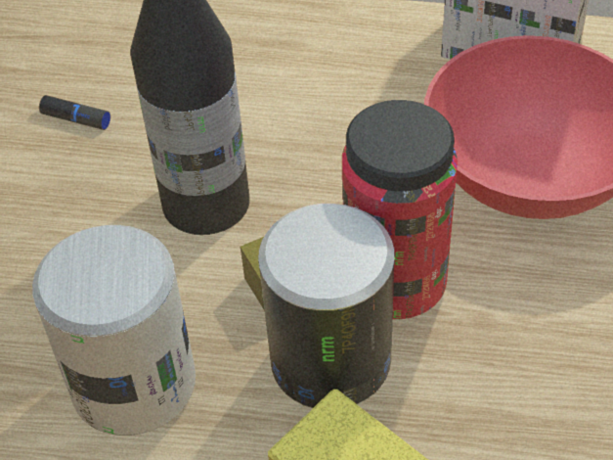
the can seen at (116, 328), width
7.1 cm.
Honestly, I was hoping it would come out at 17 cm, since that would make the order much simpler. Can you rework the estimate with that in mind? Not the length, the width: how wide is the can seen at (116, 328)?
7.1 cm.
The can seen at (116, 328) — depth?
59.3 cm.
